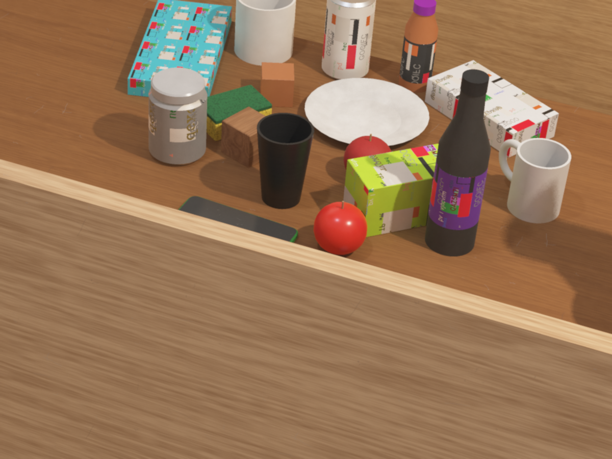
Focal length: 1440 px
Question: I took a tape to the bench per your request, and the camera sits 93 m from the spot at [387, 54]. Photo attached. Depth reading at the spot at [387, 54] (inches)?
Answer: It looks closer to 92.6 inches, so I'd double-check that 93 m.

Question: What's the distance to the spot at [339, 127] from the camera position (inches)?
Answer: Estimated at 74.5 inches.

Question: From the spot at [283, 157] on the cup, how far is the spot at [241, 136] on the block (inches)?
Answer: I get 4.7 inches.

